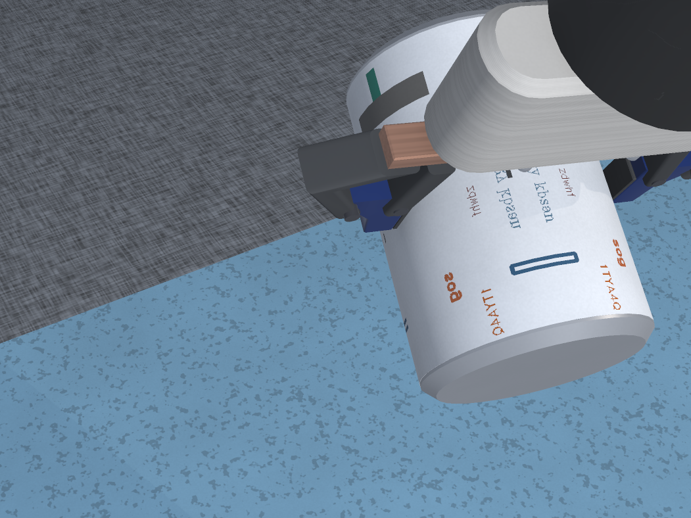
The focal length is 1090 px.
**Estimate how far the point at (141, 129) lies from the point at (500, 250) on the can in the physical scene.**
67 inches

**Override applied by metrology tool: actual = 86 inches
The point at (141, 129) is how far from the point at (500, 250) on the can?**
86 inches

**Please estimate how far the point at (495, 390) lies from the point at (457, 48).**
5.5 inches

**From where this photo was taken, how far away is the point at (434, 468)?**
22.4 inches

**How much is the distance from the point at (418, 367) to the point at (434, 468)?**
6.1 inches

